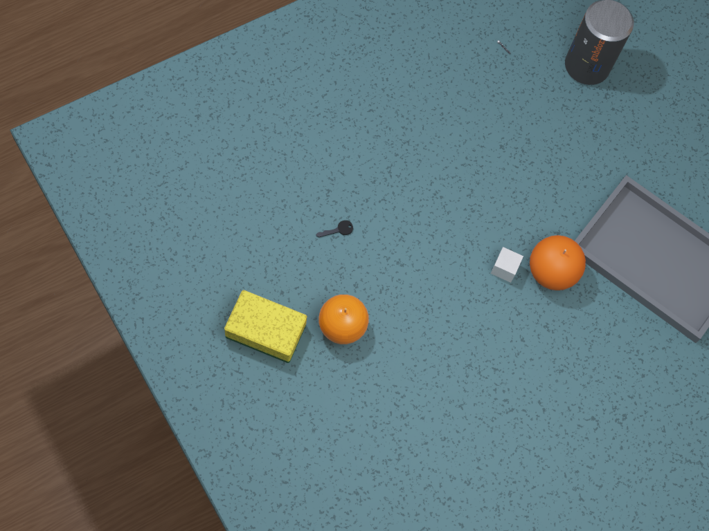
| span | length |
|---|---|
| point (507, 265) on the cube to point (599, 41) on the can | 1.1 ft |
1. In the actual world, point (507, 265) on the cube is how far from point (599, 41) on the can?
1.1 ft.
